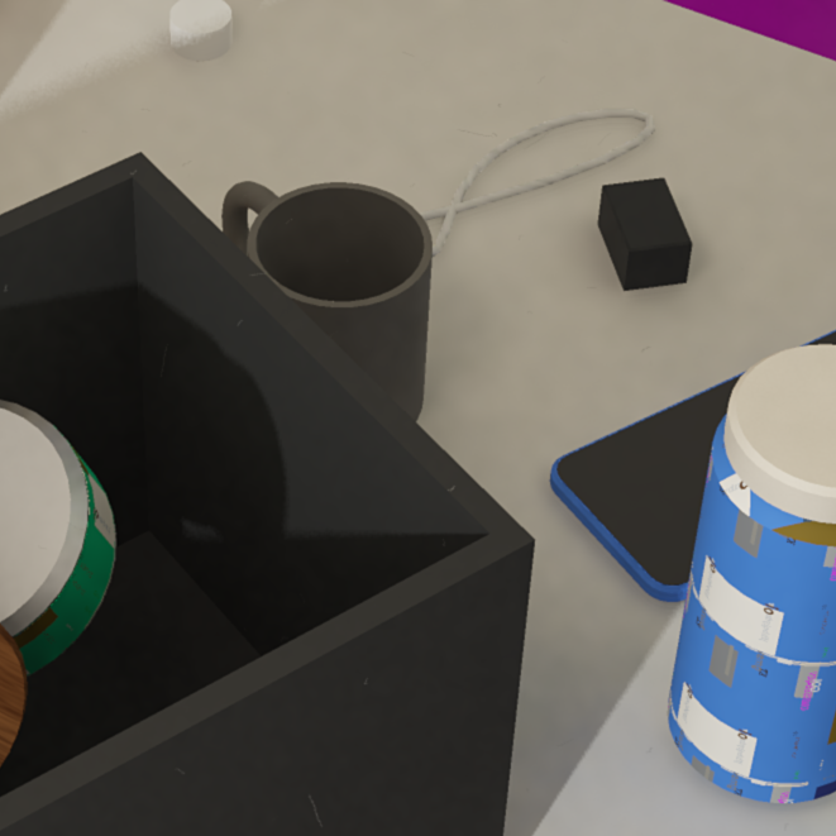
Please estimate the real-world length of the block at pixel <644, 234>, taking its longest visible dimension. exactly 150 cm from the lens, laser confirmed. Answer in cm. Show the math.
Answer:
Depth = 150.0 cm (from the question)
Edge pixels: (625, 183), (665, 285)
Apparent span = √((665 − 625)² + (285 − 183)²) = 110 px
Focal length ≈ 2770 px
True span = depth × apparent span ÷ focal length = 150.0 × 110 ÷ 2770 = 6.0 cm
